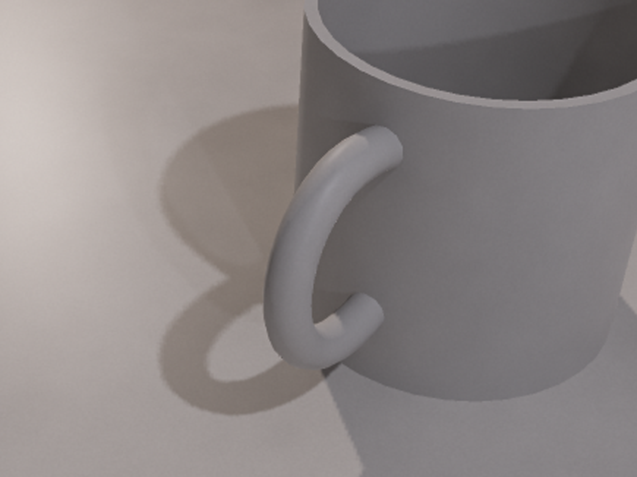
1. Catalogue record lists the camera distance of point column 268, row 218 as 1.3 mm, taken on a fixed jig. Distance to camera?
It looks closer to 359 mm, so I'd double-check that 1.3 mm.
